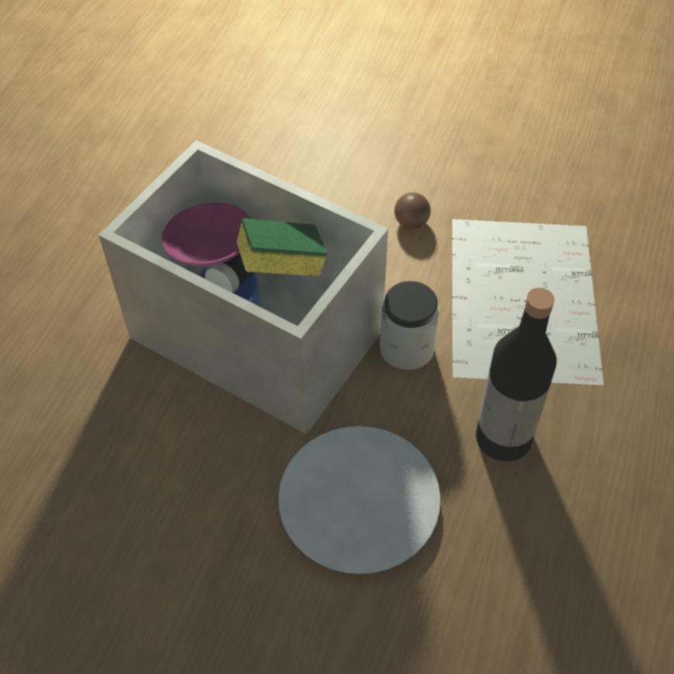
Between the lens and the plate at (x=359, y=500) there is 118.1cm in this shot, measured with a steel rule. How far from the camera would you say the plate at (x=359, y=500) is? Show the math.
Distance from the camera ≈ 118.1 cm, as given
Answer: 118.1 cm
